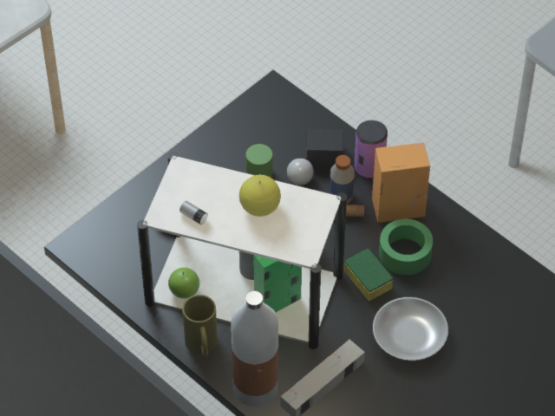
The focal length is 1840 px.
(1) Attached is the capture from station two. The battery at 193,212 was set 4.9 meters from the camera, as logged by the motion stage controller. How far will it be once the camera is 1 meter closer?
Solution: 3.9 meters.
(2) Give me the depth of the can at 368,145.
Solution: 5.36 meters.
